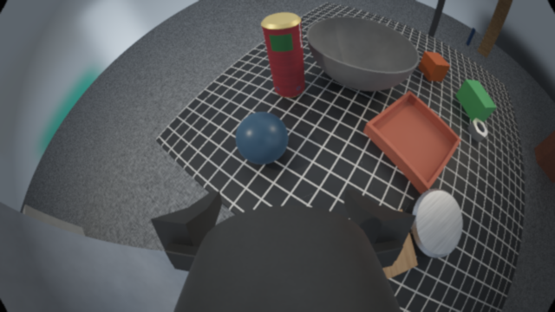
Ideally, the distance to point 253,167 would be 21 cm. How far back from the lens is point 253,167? 26 cm
